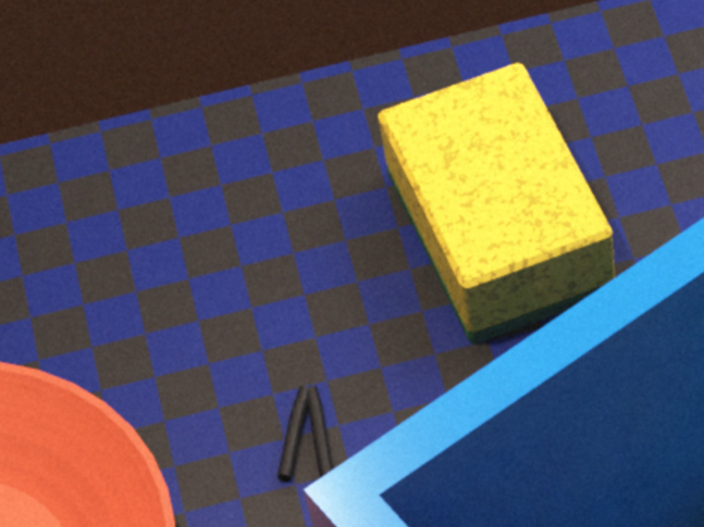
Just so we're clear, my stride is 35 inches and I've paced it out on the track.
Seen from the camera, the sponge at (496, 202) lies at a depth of 39.8 inches.
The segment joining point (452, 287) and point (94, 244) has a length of 5.5 inches.
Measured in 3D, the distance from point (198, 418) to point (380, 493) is 11.6 inches.
